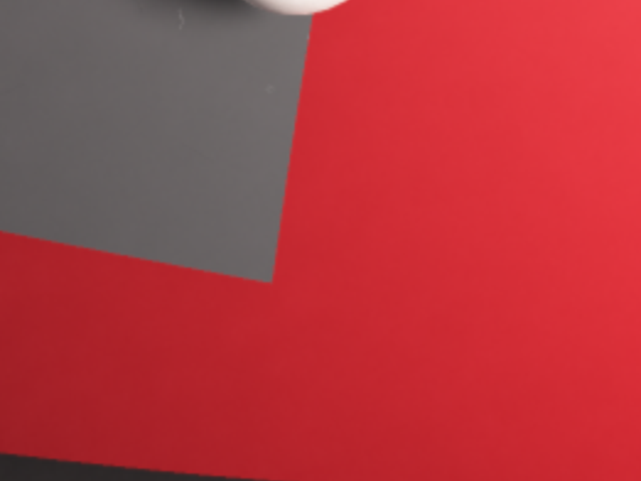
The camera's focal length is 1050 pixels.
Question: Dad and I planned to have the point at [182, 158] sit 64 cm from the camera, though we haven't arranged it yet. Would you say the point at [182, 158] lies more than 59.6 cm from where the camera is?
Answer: no

